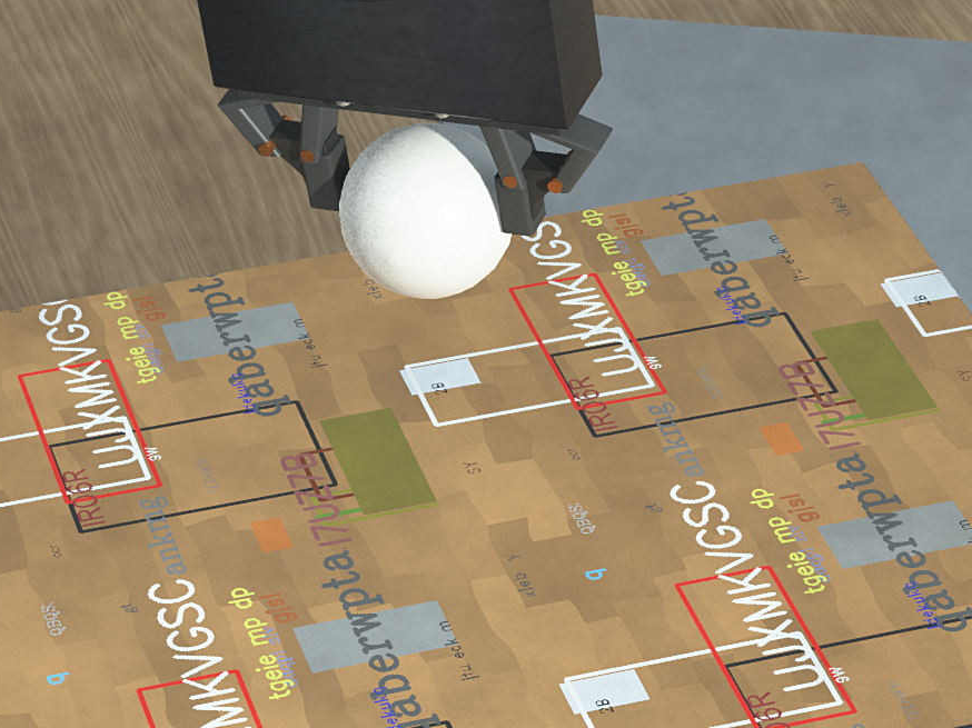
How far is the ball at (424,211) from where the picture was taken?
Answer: Looks like 134 cm.
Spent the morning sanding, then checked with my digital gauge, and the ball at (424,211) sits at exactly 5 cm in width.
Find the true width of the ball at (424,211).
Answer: I'll go with the given 5 cm.
